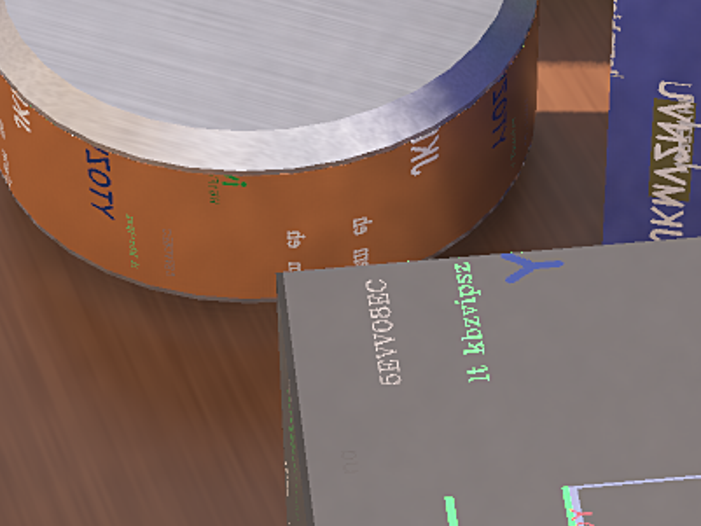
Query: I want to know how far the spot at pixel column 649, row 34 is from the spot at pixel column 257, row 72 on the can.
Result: 66 mm.
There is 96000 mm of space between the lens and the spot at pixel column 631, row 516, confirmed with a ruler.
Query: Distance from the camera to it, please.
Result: I think there's been a mix-up: it looks like 392 mm, not 96000 mm.
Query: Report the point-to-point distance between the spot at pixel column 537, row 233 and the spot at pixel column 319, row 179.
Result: 46 mm.
